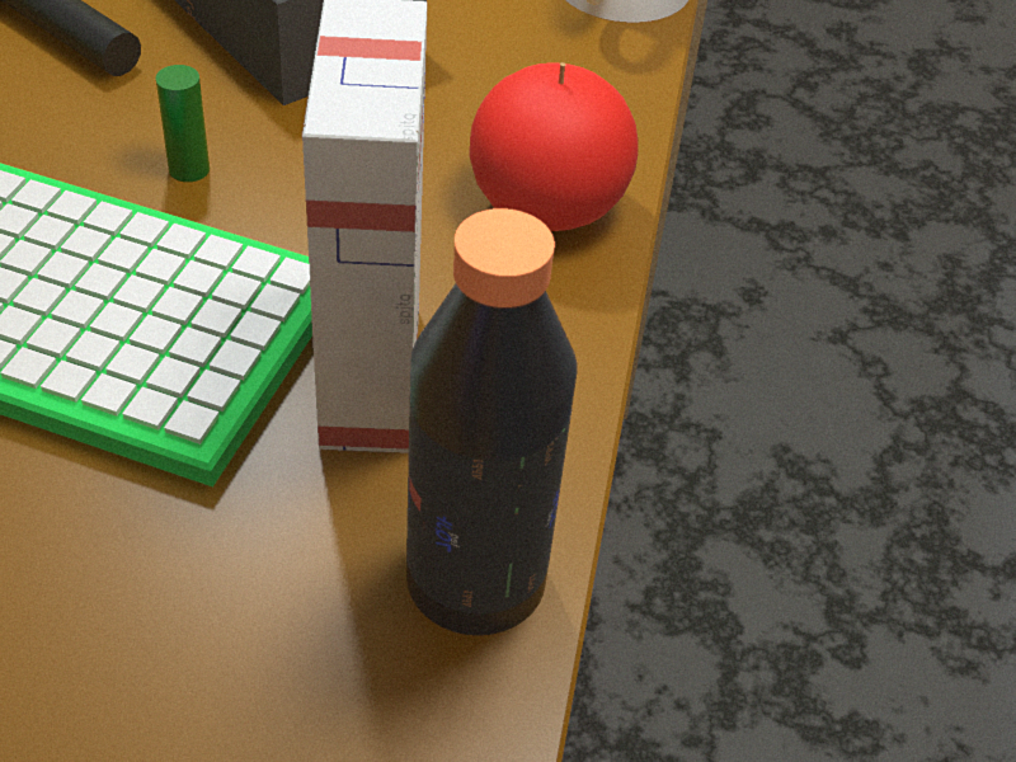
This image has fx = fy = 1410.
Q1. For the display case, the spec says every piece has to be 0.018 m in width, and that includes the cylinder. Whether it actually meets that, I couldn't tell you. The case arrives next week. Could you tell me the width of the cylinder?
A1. The cylinder: about 0.02 m.

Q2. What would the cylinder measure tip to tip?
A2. Estimated 0.059 m.

